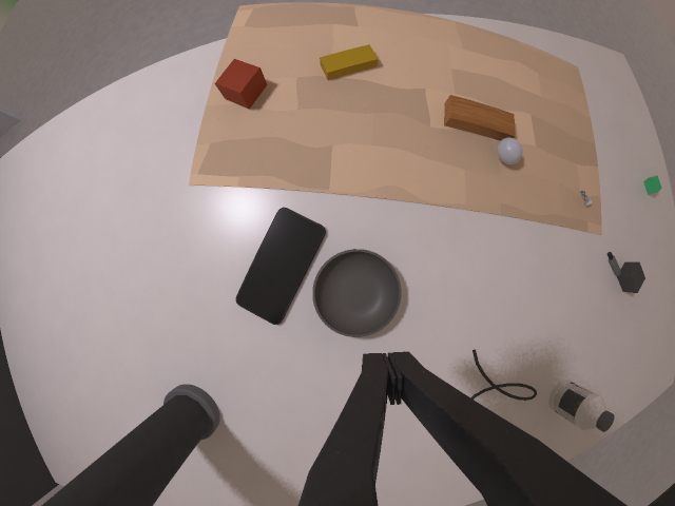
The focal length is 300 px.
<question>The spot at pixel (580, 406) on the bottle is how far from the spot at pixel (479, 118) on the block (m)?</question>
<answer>0.455 m.</answer>
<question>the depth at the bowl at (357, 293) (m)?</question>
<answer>0.381 m.</answer>
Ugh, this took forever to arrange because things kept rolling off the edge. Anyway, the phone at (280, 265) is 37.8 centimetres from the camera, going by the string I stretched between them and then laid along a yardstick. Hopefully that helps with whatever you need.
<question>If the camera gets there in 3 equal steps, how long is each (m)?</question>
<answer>0.126 m.</answer>
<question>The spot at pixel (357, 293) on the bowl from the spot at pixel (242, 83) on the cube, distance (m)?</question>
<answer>0.32 m.</answer>
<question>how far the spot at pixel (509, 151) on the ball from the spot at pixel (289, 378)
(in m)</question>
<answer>0.438 m.</answer>
